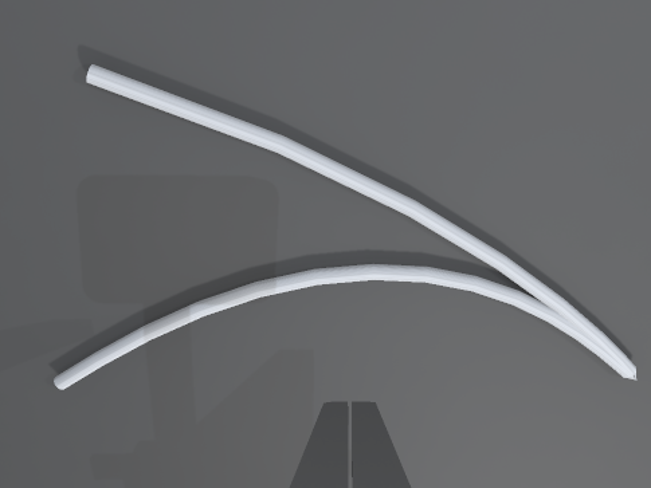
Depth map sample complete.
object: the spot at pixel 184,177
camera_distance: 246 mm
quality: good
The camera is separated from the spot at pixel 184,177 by 246 mm.
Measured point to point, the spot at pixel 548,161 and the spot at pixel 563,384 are 109 mm apart.
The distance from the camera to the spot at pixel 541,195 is 250 mm.
